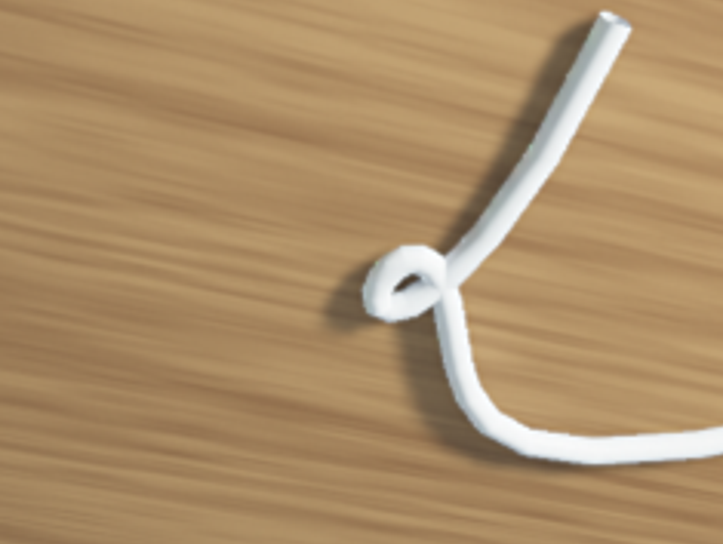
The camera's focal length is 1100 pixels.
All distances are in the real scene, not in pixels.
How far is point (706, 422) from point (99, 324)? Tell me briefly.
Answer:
Approximately 14.2 cm.
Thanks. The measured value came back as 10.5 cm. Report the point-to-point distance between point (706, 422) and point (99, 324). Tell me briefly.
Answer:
Based on your figure, 10.5 cm.
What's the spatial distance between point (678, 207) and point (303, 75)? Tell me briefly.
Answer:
6.2 cm
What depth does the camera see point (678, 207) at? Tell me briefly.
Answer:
It's 17.2 cm away.
